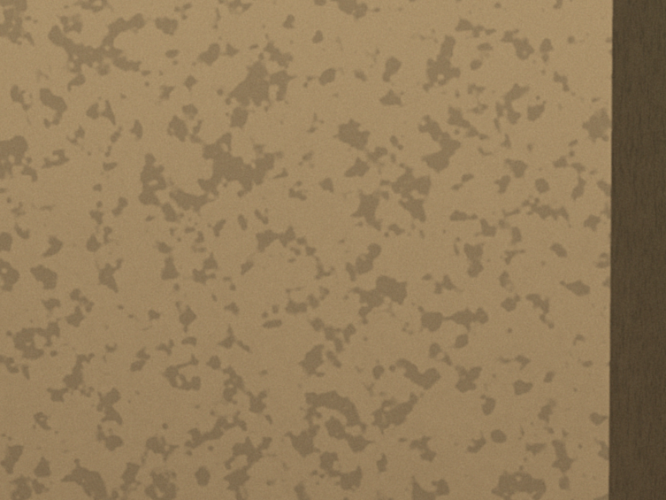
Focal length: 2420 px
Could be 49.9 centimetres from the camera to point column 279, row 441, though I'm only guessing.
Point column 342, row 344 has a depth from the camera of 31.8 centimetres.
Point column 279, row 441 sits 32.2 centimetres from the camera.
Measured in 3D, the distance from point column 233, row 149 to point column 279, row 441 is 4 centimetres.
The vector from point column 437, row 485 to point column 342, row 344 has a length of 2.2 centimetres.
